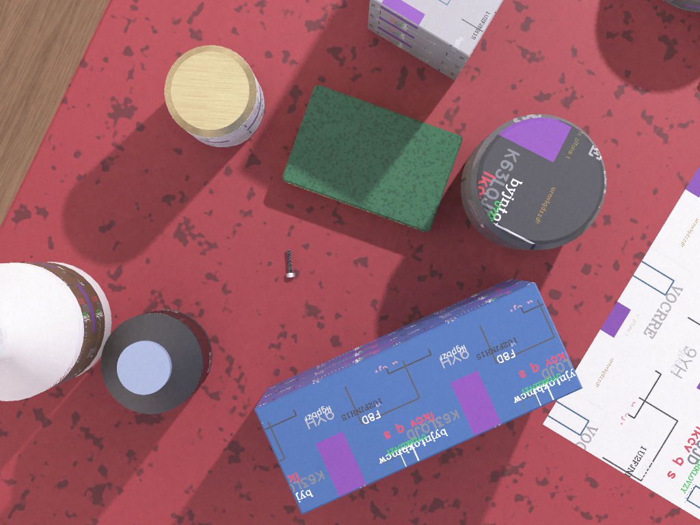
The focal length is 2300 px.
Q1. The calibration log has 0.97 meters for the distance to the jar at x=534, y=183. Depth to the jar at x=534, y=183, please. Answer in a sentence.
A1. The camera is 0.97 meters from the jar at x=534, y=183.

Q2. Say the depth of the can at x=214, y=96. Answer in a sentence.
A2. The depth is 0.98 meters.

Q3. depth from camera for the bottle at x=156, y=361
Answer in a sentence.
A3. That's 0.96 meters.

